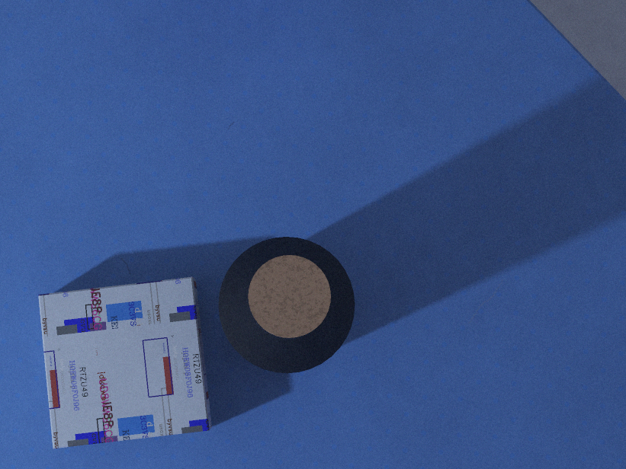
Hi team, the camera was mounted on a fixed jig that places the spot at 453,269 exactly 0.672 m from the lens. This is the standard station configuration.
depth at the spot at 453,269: 0.672 m.
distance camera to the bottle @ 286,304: 0.436 m.
